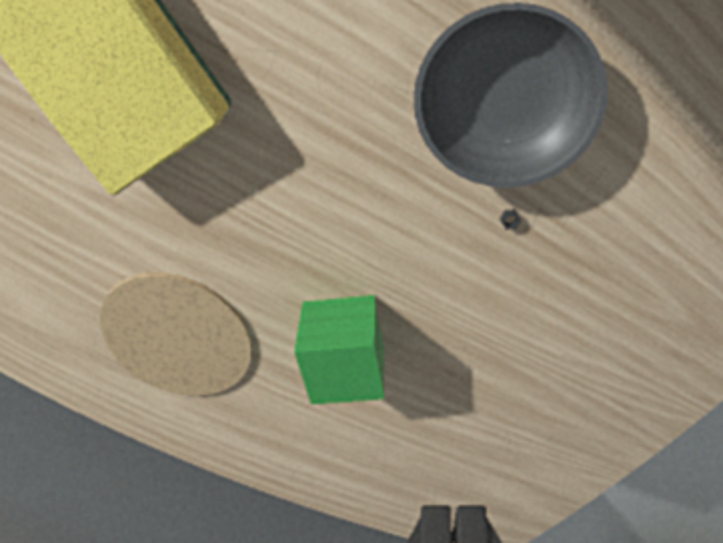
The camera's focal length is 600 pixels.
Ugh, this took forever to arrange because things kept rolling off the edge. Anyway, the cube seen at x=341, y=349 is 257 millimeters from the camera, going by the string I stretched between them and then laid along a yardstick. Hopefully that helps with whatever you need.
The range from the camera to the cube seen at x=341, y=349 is 257 millimeters.
